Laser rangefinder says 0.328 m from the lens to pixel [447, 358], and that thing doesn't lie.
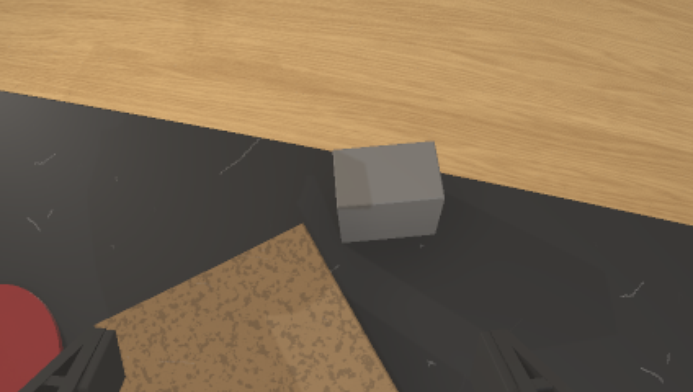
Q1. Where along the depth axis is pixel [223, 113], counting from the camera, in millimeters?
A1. approximately 1436 millimetres

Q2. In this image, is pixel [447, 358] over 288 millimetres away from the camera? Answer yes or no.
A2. yes

